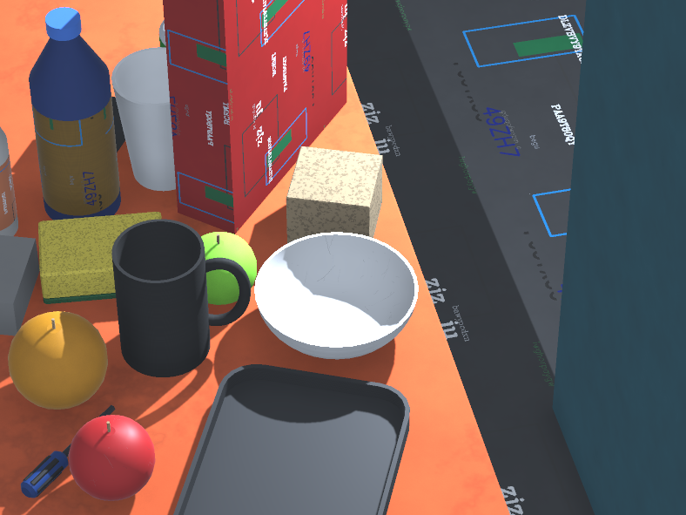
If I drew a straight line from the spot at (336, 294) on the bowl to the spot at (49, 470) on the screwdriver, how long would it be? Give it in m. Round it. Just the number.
0.3
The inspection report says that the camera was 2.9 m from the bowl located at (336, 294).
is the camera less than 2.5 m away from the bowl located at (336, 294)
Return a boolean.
False
